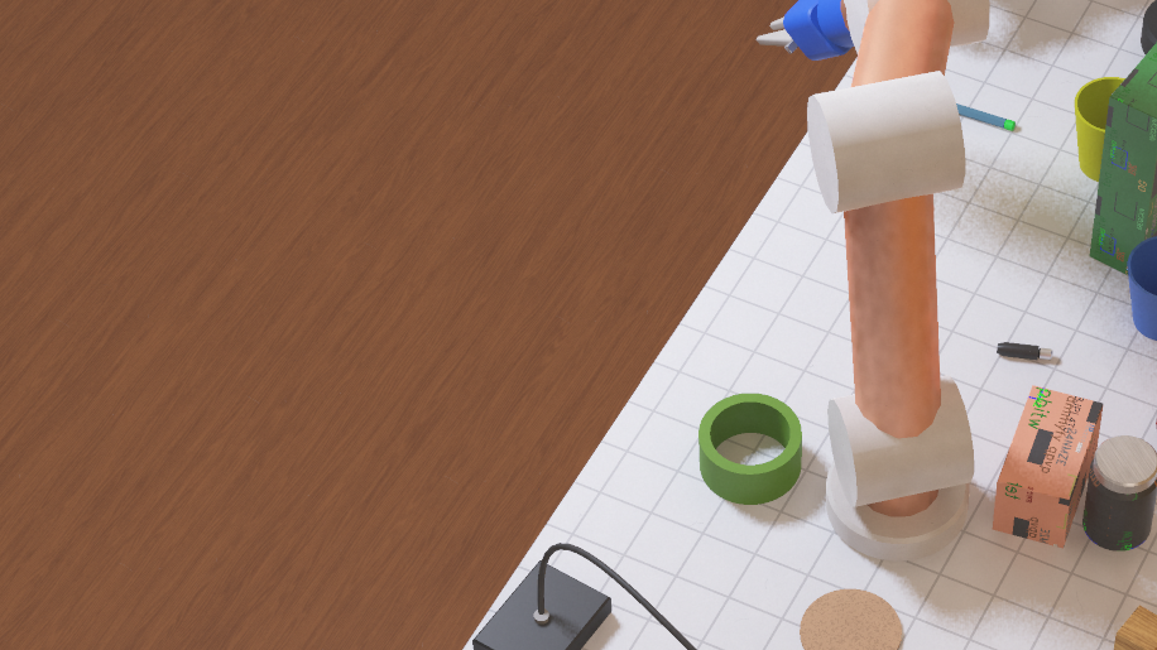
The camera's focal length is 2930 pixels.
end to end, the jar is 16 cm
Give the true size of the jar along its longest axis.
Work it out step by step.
Actual size = 16.0 cm (from the question)
There's nothing to calculate: the length is 16.0 cm.
